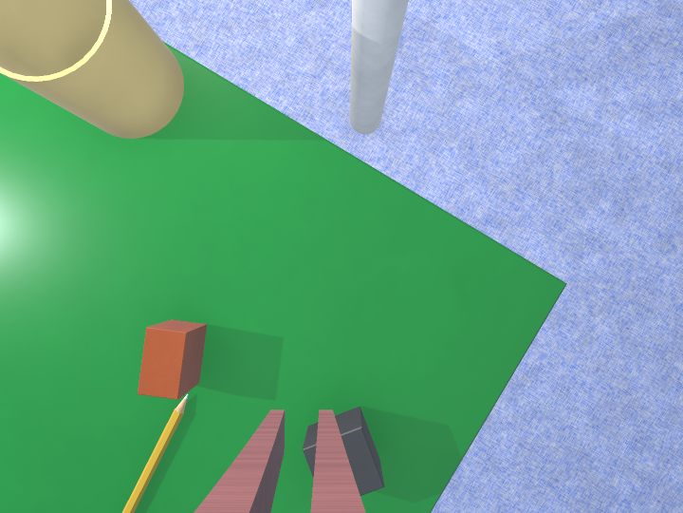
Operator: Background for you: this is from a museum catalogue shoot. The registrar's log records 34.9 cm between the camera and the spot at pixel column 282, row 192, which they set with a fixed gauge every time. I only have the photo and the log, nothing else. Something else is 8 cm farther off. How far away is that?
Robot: 42.9 cm
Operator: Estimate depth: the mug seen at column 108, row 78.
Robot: 26.6 cm
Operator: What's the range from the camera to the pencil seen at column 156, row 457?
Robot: 33.7 cm
